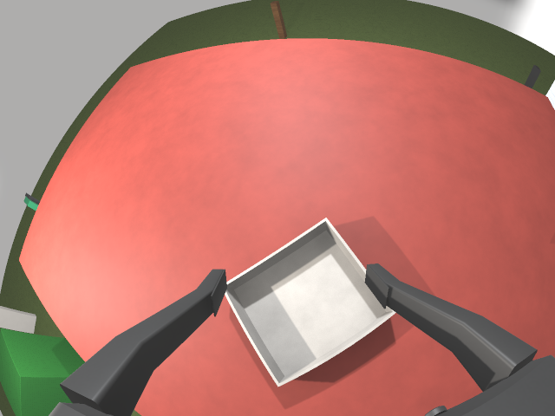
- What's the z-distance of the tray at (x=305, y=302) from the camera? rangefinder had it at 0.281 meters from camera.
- 0.281 meters
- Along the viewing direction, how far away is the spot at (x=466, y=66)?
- 0.404 meters
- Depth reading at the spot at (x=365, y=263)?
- 0.288 meters
